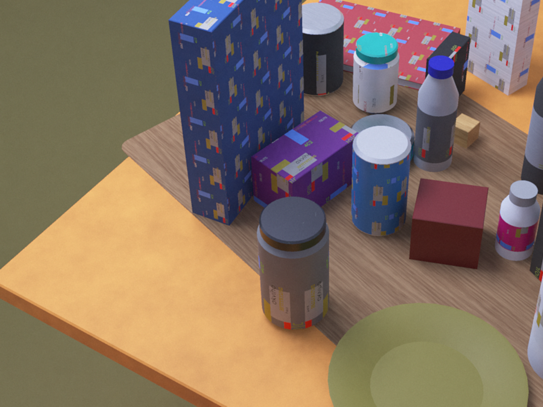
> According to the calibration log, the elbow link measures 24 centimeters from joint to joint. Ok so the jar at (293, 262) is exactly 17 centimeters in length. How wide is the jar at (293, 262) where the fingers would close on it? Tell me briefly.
8.3 centimeters wide.
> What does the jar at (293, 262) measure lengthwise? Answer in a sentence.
That's given as 17 centimeters.
